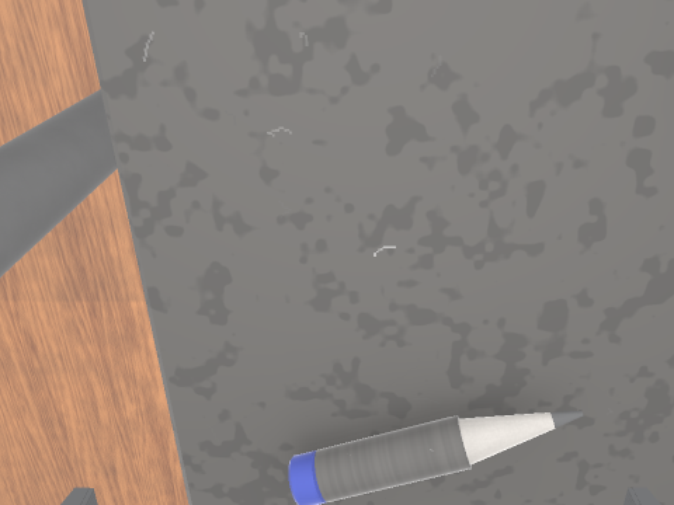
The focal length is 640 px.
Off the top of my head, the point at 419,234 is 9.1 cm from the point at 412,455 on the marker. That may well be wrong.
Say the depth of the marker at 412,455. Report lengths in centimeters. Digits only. 18.6
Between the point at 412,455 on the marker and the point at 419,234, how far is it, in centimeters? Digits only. 6.7
